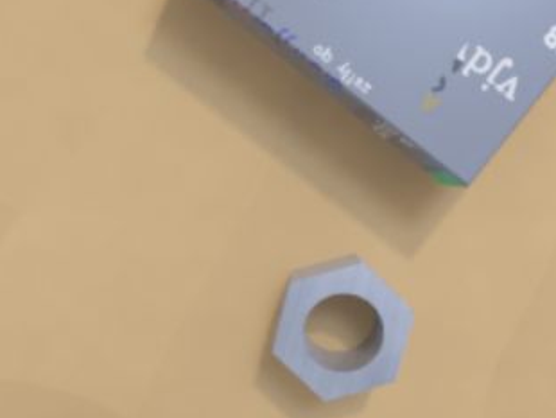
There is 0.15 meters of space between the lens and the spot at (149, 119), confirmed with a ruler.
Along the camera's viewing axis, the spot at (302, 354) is 0.137 meters out.
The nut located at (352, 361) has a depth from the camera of 0.143 meters.
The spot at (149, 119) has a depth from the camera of 0.15 meters.
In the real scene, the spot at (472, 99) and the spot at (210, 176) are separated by 0.066 meters, point to point.
